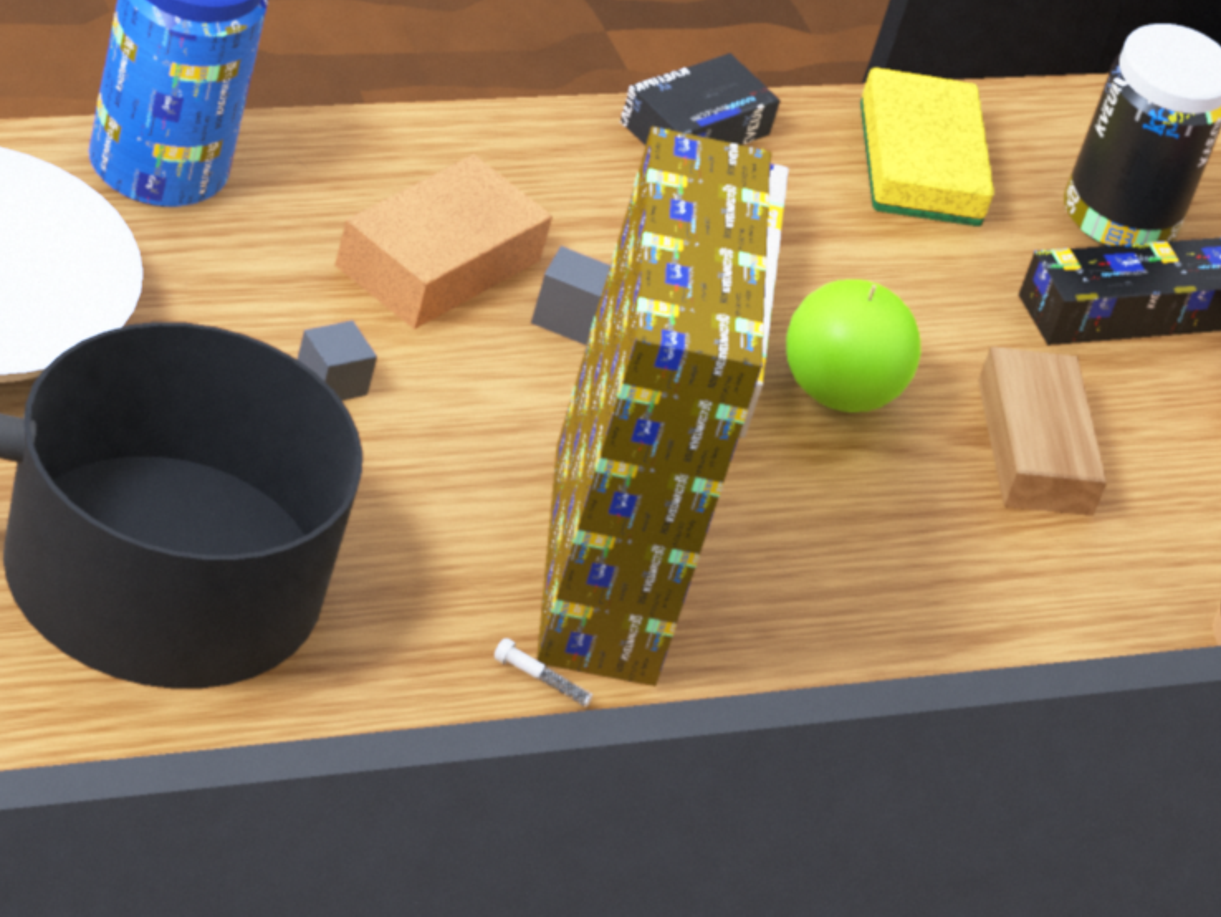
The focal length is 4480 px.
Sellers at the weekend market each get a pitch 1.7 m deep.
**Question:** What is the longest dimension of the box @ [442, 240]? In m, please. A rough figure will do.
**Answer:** about 0.1 m

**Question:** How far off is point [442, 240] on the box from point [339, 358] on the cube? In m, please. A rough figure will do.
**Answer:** about 0.1 m

